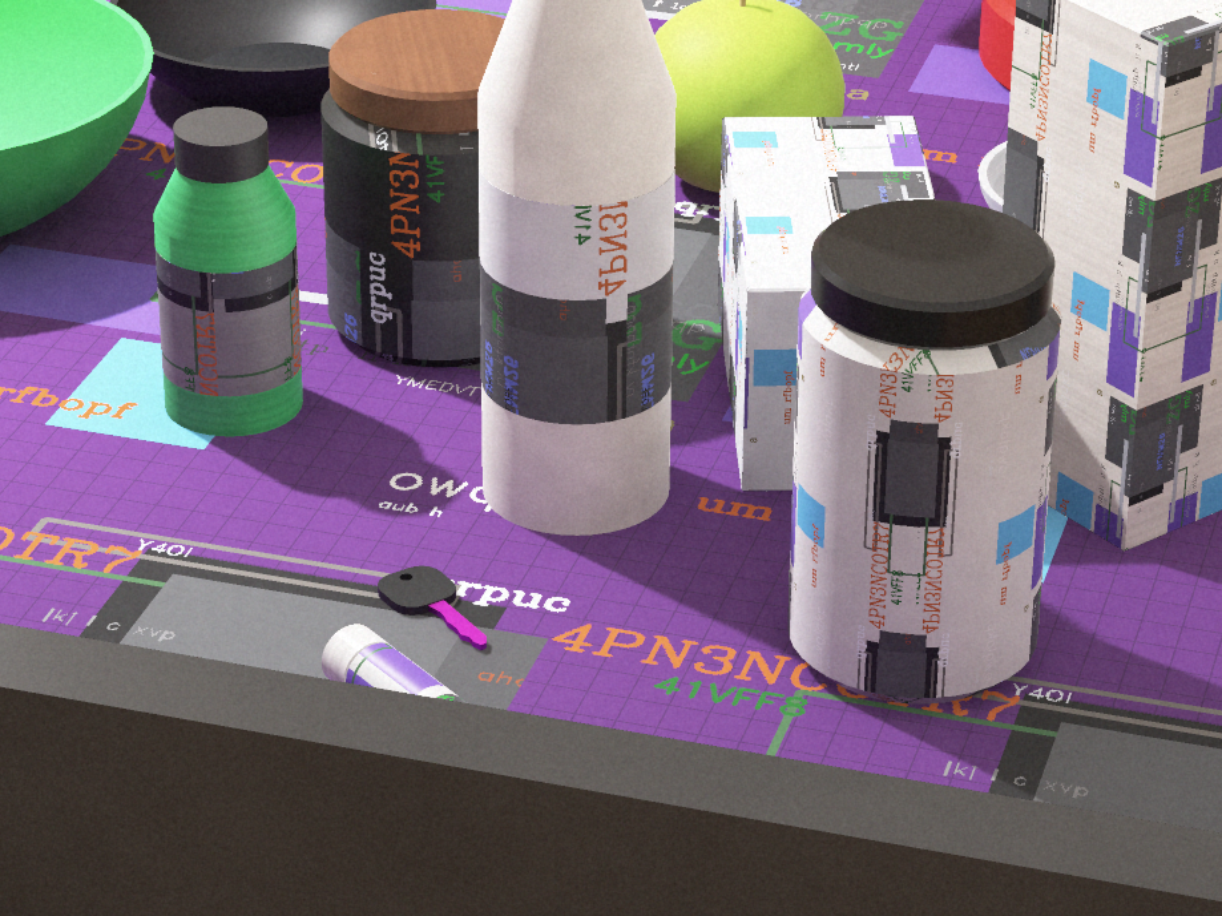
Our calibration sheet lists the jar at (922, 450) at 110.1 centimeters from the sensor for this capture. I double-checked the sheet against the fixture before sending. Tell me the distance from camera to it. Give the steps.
Distance from the camera = 110.1 cm (your figure)
No estimate is needed, so the answer is 110.1 cm.
